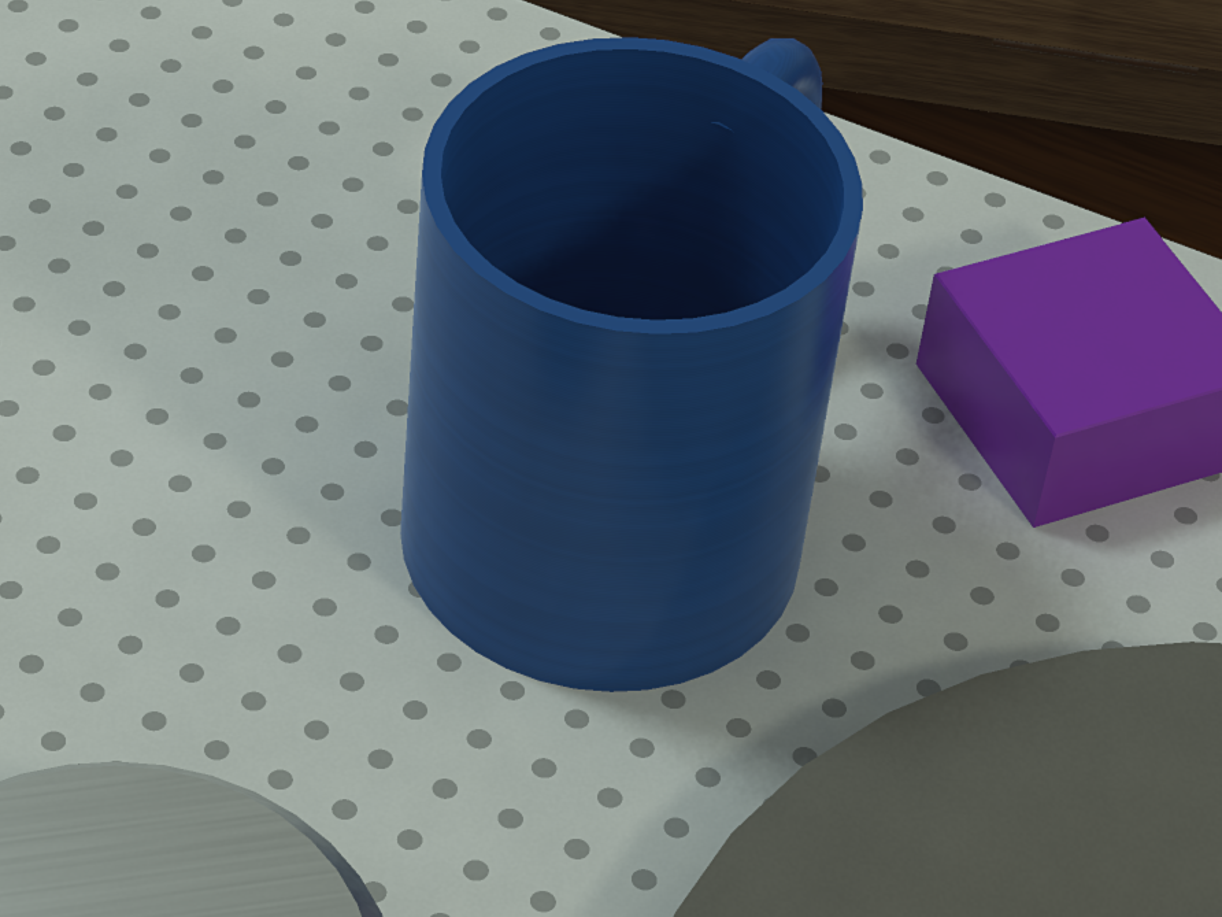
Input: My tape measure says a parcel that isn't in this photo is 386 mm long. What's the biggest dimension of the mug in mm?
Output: About 109 mm.
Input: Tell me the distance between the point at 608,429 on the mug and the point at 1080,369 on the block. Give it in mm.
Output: About 111 mm.
